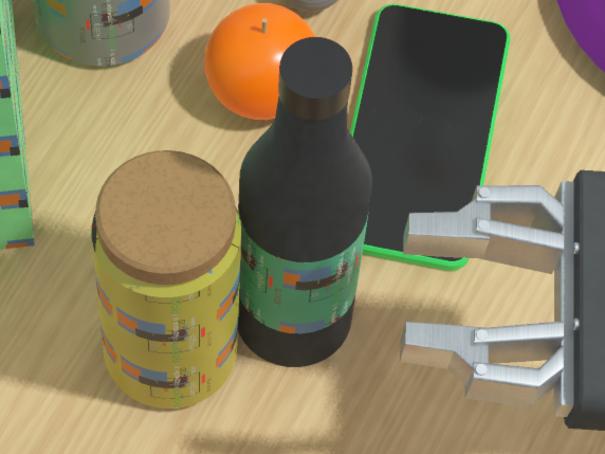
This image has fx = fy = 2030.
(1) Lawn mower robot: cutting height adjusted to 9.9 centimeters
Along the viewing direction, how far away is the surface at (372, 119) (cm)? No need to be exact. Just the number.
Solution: 109
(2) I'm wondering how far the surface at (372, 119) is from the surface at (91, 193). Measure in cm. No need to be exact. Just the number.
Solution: 15
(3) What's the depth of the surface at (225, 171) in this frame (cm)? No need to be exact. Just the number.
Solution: 108
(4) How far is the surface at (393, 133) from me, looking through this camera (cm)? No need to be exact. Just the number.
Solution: 108
